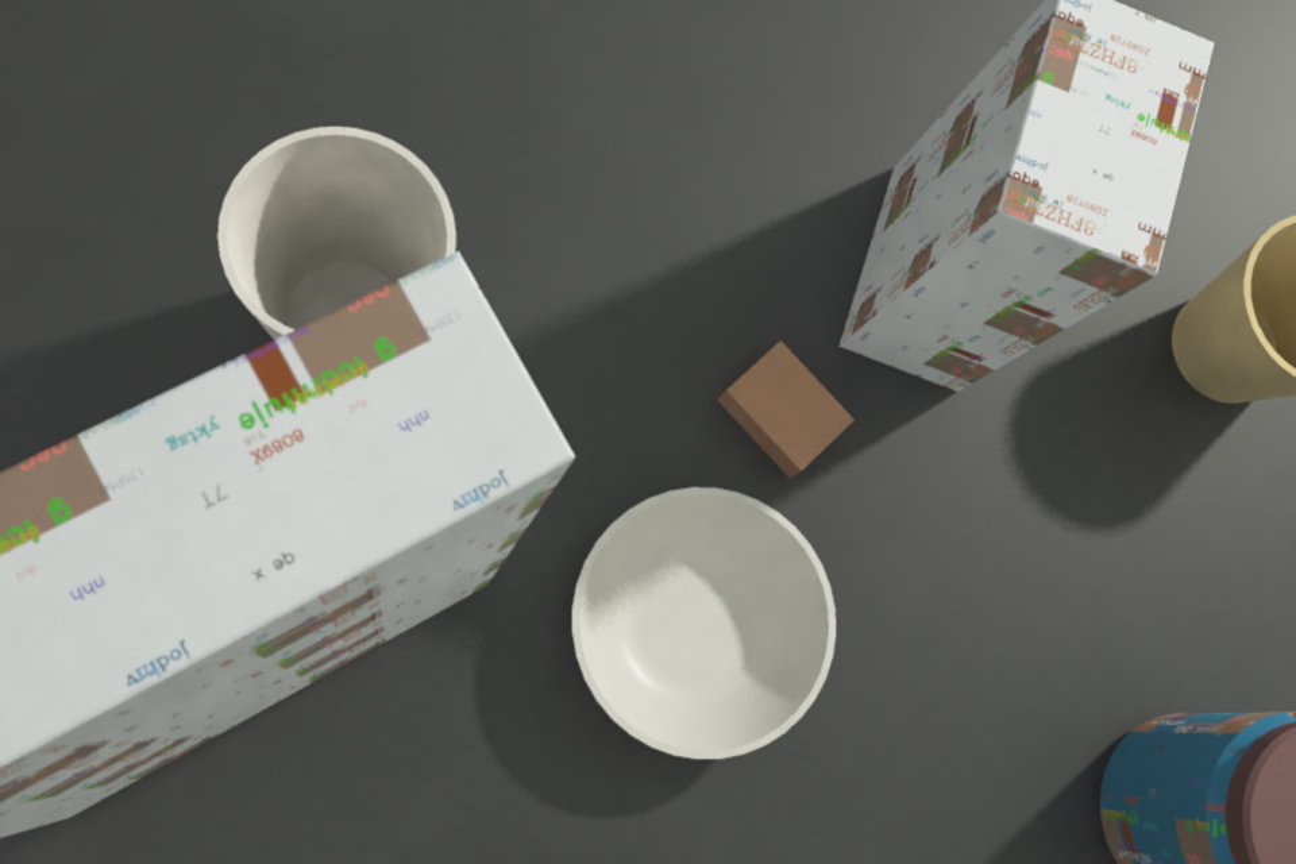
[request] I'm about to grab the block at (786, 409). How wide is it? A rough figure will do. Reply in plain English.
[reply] The width across the block at (786, 409) works out to 0.05 metres.
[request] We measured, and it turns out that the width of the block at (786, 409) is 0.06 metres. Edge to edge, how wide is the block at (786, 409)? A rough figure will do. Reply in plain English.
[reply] The span of the block at (786, 409) from edge to edge is 0.06 metres.
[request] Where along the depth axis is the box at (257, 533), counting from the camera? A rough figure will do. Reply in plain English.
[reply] Measured from the camera, the box at (257, 533) is 0.36 metres away.
